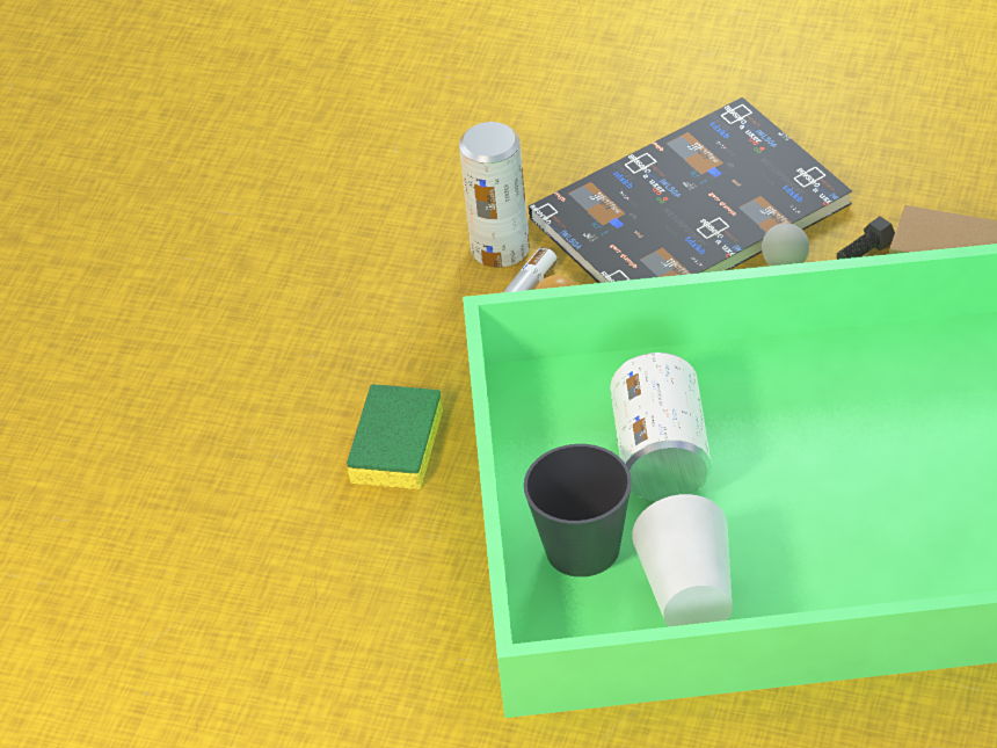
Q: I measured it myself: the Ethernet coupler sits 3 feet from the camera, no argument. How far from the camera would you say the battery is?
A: approximately 8.9 feet
